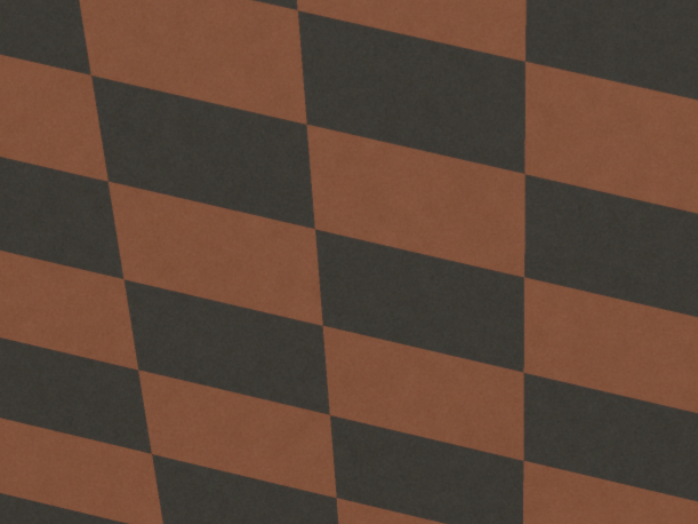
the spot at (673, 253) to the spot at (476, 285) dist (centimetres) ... 4
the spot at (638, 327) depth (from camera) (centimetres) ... 80
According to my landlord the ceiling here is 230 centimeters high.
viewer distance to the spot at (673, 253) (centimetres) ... 77
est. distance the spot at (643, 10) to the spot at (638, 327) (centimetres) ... 11
